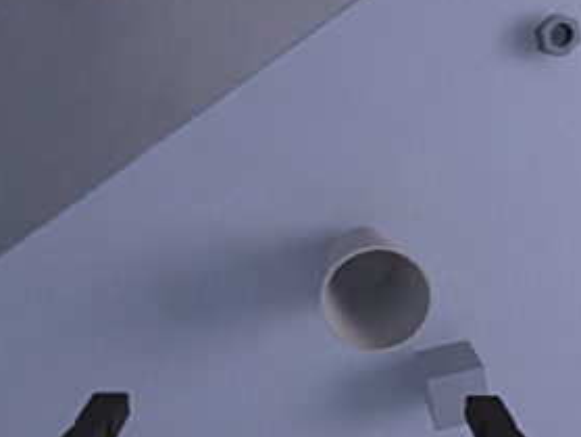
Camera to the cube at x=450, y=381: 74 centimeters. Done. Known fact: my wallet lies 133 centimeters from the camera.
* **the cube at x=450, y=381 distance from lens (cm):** 74
